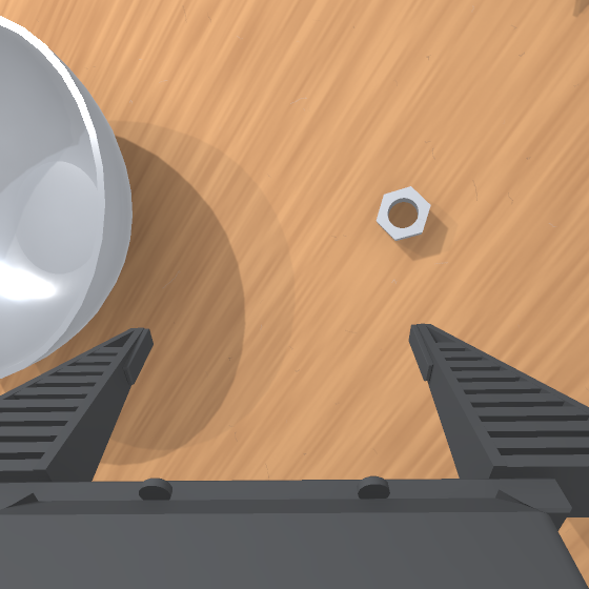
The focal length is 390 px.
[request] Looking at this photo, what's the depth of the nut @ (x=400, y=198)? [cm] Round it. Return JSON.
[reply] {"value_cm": 16}
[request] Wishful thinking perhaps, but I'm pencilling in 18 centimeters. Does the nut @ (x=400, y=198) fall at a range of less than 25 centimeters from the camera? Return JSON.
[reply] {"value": true}
